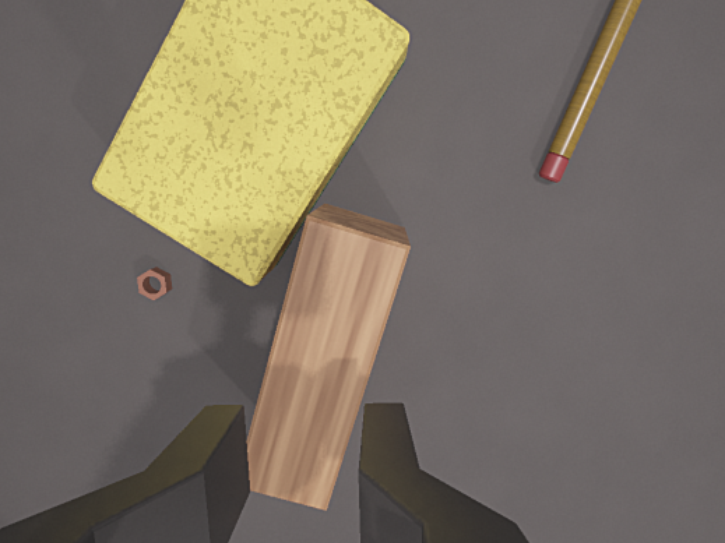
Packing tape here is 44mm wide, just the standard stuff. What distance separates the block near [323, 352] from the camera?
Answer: 182mm
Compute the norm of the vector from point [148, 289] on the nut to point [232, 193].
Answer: 79mm
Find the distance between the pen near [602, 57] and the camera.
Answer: 197mm
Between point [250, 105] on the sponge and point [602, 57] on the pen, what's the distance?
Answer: 144mm
